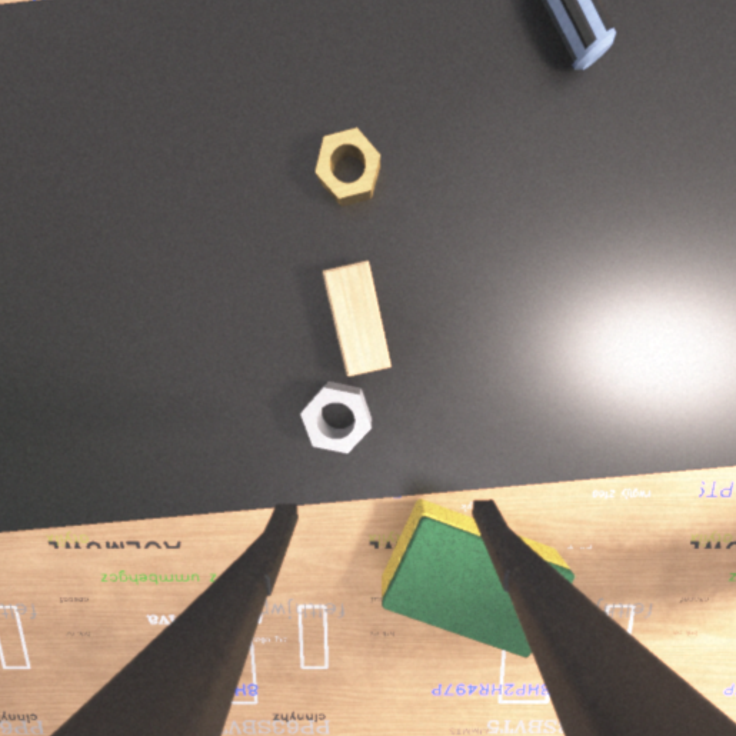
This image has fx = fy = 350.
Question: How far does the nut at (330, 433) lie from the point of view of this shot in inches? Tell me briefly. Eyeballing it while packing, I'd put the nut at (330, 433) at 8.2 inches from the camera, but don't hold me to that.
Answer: Estimated at 9.1 inches.

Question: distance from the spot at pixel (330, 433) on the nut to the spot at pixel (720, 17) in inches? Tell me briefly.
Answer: Looks like 12.9 inches.

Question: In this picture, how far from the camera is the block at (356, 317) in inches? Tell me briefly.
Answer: Approximately 8.4 inches.

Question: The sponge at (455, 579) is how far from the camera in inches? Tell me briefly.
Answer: I'd estimate 9.1 inches.

